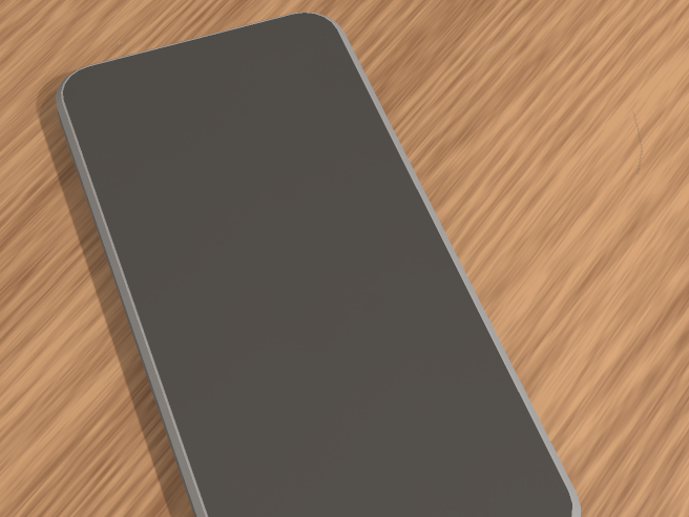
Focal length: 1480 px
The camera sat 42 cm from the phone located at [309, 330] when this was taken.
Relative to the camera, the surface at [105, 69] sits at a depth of 47.1 cm.
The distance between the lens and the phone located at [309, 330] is 42 cm.
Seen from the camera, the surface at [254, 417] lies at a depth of 40.4 cm.
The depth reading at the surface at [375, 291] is 42.8 cm.
